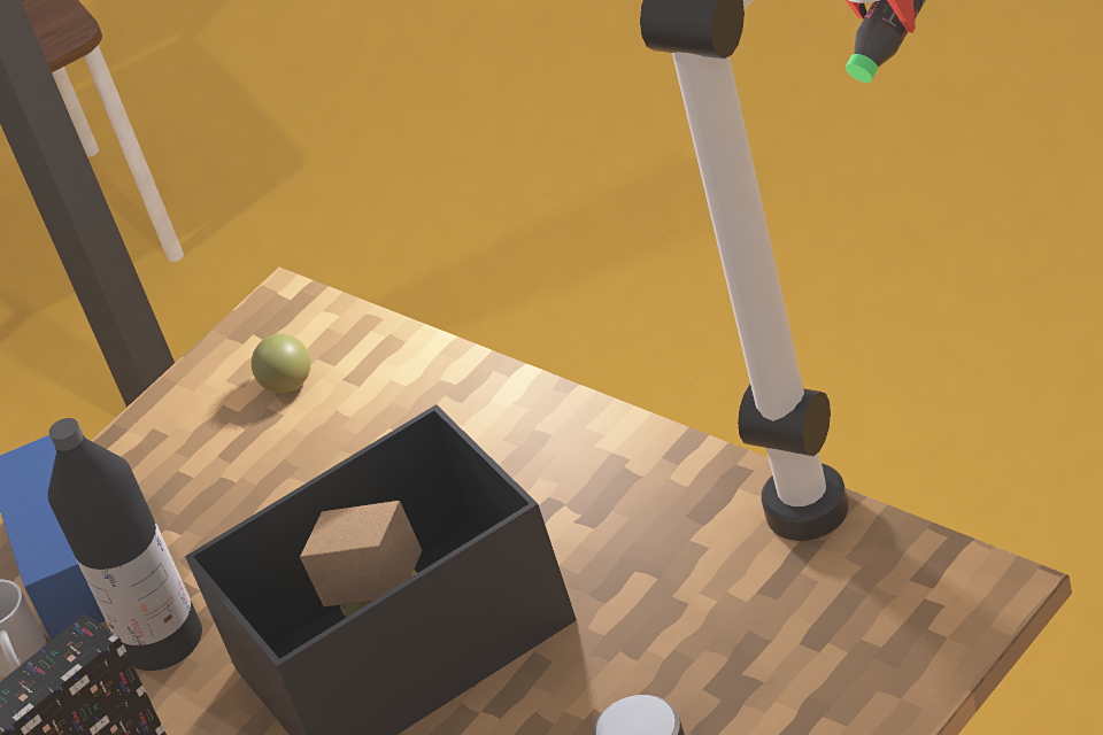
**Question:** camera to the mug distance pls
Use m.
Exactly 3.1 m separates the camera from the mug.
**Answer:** 3.1

